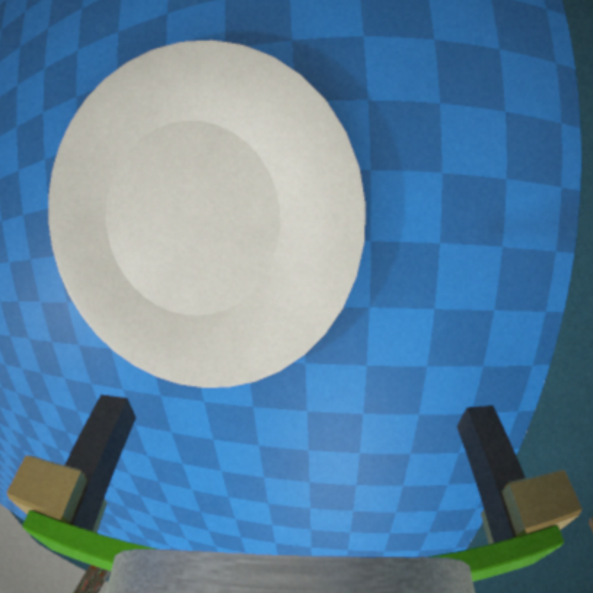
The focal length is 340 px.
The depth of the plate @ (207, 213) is 7.3 in.
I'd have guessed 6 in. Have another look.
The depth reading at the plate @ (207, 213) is 7.3 in.
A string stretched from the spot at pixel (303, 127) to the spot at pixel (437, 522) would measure 13.1 in.
